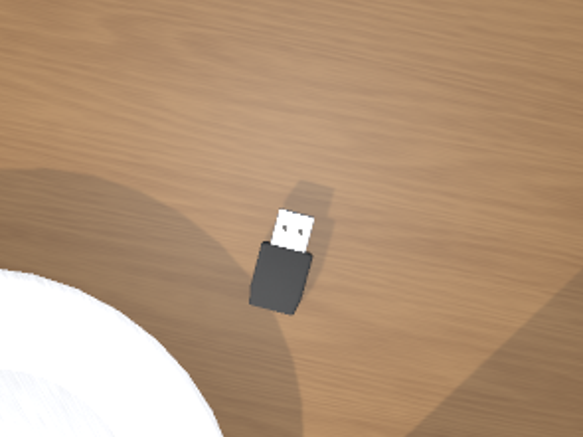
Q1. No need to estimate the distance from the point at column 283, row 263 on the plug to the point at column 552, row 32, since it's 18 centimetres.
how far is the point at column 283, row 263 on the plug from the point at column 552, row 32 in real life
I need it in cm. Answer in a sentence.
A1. Measured point to point, the point at column 283, row 263 on the plug and the point at column 552, row 32 are 18 centimetres apart.

